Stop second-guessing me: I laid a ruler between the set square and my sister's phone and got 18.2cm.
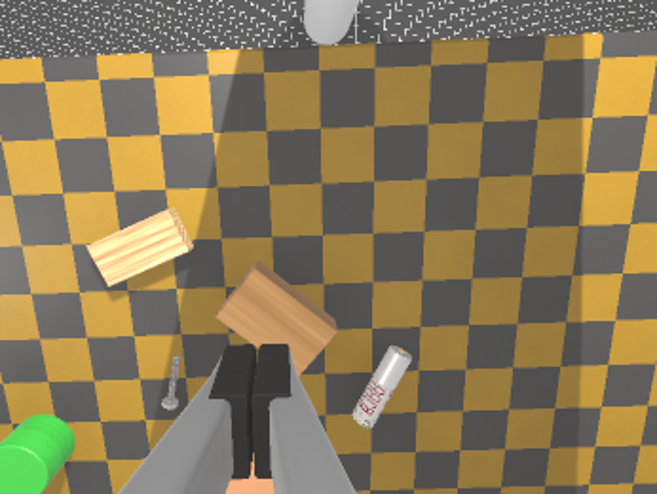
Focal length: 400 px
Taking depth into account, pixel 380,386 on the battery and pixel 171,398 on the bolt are 12.5cm apart.
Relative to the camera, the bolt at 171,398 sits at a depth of 23.3cm.
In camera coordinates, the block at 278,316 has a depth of 21.3cm.
